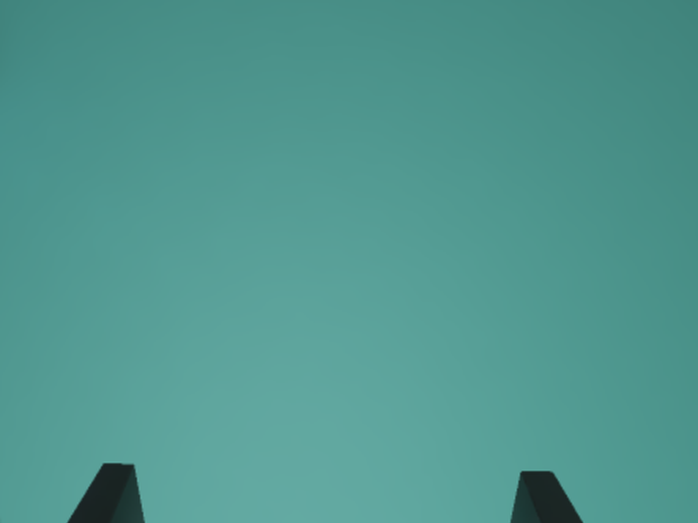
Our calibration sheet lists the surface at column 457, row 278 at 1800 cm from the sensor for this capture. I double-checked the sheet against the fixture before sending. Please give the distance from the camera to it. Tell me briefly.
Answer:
Roughly 25.2 cm. The 1800 cm figure must have the wrong number or unit.
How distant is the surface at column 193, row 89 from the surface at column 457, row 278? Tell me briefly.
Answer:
13.5 cm or so.
